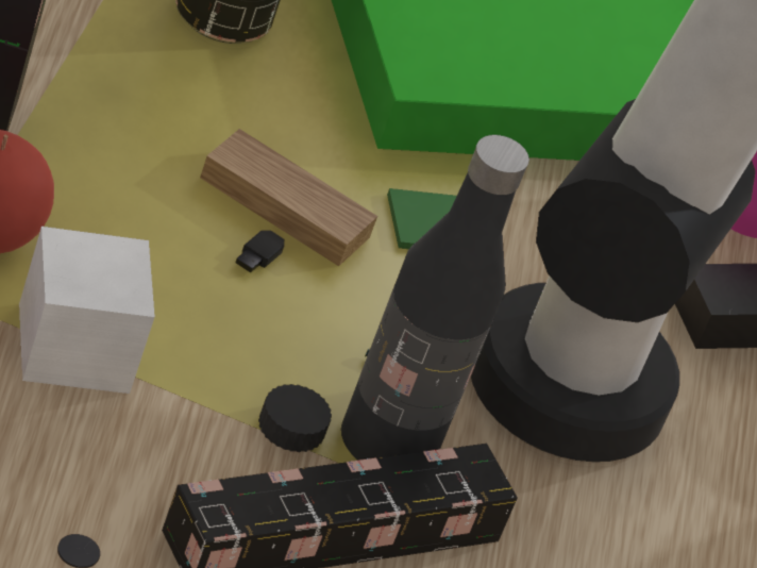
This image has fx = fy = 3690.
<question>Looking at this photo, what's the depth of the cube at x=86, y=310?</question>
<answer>2.1 metres</answer>
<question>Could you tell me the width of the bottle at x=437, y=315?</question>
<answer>0.06 metres</answer>
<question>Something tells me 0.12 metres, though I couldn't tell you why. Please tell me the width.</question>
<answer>0.06 metres</answer>
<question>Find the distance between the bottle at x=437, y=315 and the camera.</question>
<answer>2.08 metres</answer>
